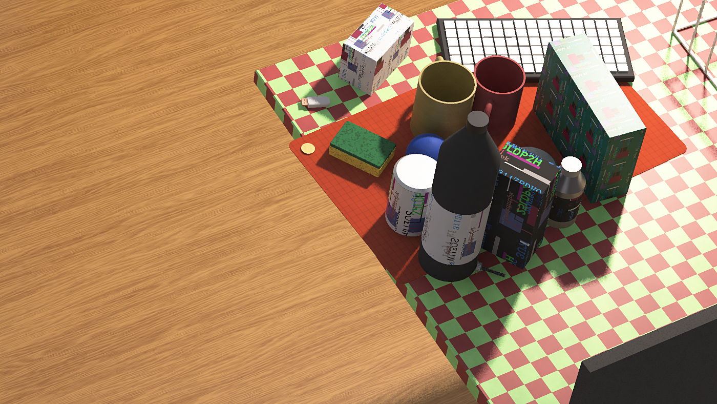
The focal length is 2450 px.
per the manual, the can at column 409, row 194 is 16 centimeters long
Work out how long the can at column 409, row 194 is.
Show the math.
Real size ~ 16.0 cm (from the question)
No estimate is needed, so the answer is 16.0 cm.
